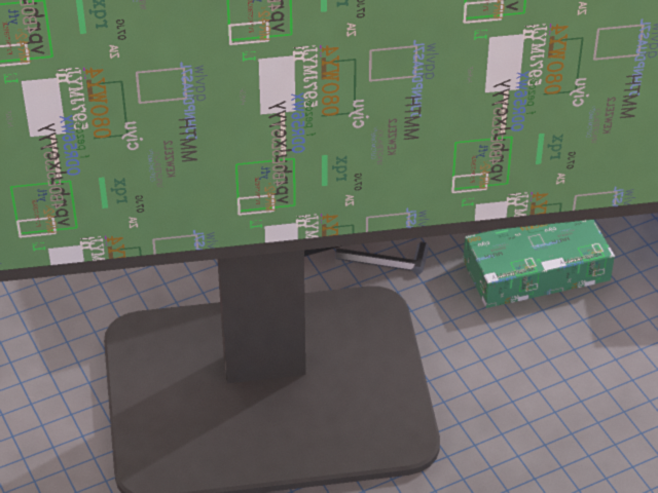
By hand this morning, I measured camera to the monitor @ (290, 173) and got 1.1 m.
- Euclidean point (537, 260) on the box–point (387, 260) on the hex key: 0.11 m
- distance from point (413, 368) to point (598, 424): 0.14 m
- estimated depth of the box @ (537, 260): 1.31 m
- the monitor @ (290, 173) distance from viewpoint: 1.1 m
